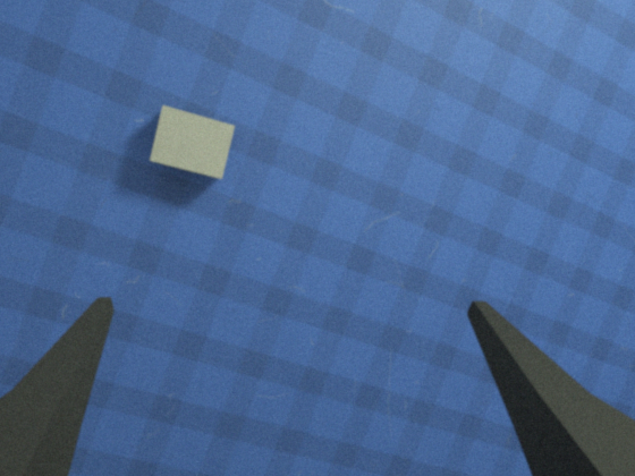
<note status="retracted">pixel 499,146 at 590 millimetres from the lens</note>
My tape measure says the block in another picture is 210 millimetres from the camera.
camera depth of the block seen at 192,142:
170 millimetres
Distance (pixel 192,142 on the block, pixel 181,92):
26 millimetres
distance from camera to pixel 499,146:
235 millimetres
